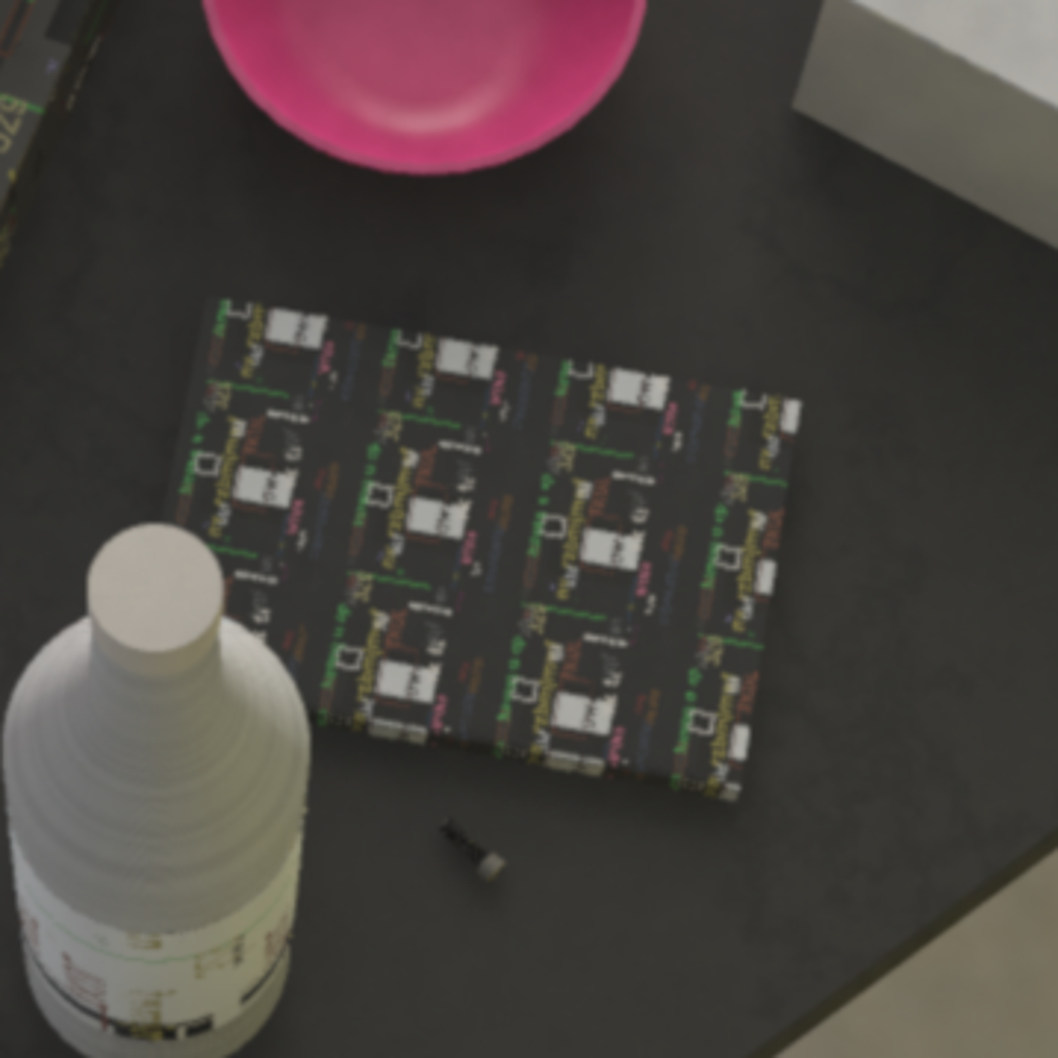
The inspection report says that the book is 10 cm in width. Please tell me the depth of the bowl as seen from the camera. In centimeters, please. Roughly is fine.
109 cm
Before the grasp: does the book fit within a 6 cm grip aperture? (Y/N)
N
